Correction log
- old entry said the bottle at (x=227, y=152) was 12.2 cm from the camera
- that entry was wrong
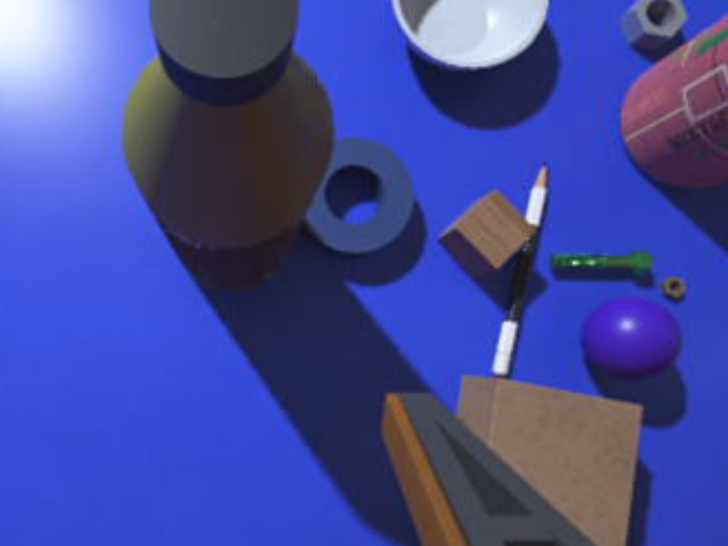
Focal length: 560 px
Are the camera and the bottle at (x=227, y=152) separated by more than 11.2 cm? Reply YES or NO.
YES.
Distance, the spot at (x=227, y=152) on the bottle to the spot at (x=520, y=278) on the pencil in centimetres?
Approximately 22.8 cm.
